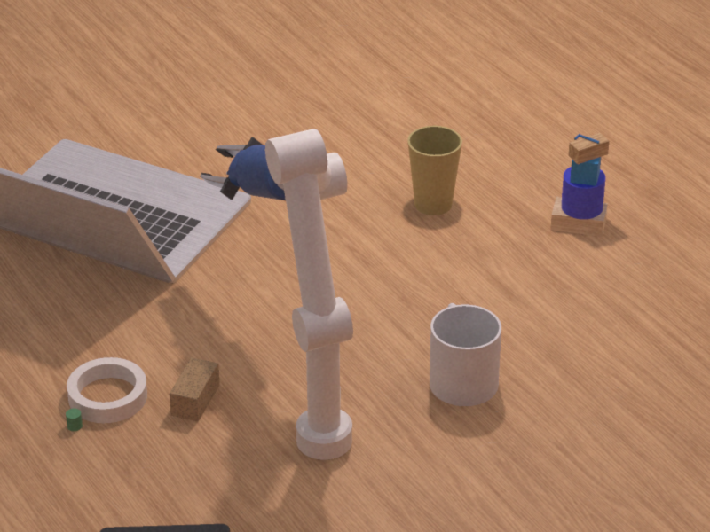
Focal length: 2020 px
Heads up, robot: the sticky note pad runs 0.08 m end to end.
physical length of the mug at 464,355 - 0.13 m.
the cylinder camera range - 2.86 m.
